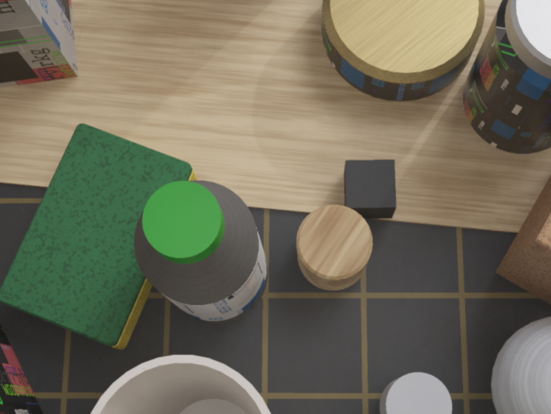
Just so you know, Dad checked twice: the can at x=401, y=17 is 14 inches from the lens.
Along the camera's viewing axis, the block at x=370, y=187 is 13.7 inches out.
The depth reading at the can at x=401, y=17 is 14 inches.
